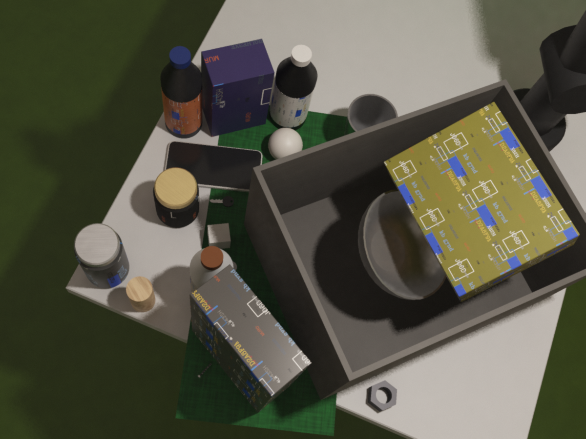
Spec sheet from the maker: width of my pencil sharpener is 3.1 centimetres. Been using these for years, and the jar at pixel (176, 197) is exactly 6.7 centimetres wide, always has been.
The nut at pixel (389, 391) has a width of 4.8 centimetres.
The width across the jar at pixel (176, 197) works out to 6.7 centimetres.
